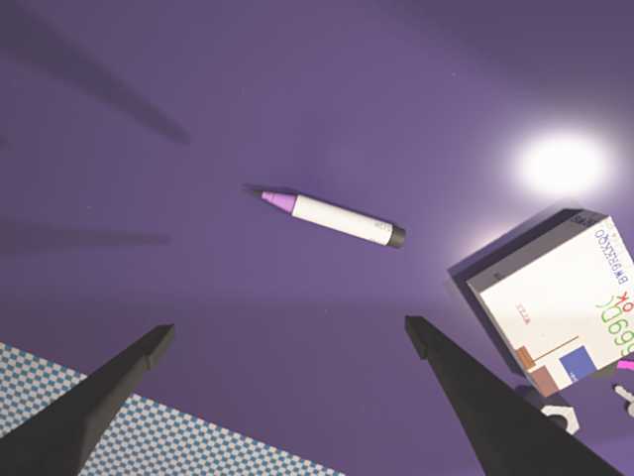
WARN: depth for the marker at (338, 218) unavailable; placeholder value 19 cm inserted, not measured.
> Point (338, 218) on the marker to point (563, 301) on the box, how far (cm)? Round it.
Roughly 18 cm.
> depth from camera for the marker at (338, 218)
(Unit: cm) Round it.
Roughly 26 cm.
